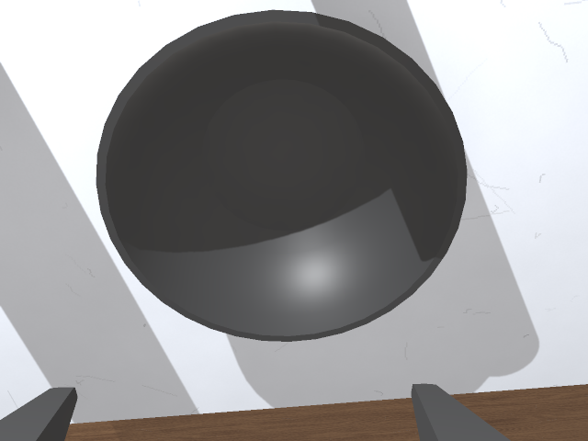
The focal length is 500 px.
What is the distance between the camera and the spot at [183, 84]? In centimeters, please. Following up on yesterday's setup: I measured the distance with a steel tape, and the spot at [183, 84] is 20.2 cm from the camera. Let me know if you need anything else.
20.2 cm
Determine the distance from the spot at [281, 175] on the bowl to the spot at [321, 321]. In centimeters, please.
~7.3 cm
